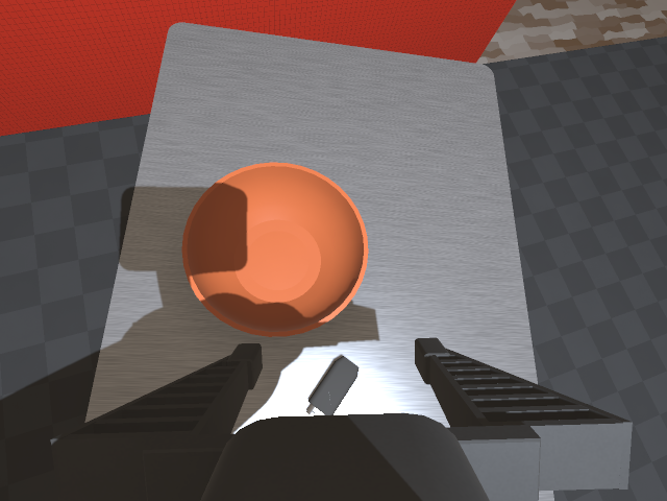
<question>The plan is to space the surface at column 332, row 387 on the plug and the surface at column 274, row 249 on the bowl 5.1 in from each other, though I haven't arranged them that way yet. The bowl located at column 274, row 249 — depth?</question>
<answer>11.1 in</answer>
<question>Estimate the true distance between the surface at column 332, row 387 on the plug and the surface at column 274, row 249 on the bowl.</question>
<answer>4.2 in</answer>
